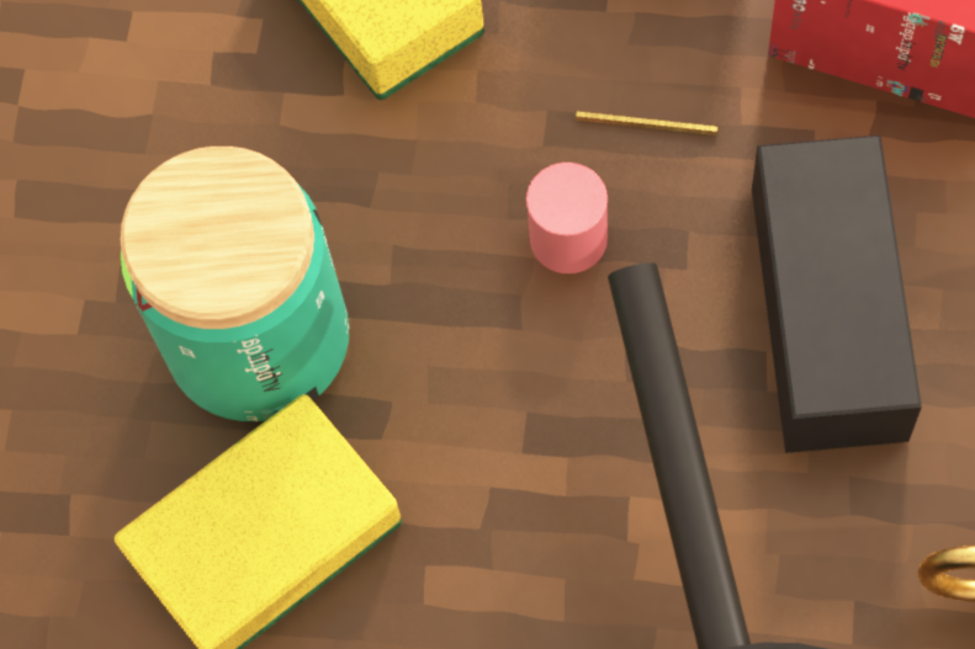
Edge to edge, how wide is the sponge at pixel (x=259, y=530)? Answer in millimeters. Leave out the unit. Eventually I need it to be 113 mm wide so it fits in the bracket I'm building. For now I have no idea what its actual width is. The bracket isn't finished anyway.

76

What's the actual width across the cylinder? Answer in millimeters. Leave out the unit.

37

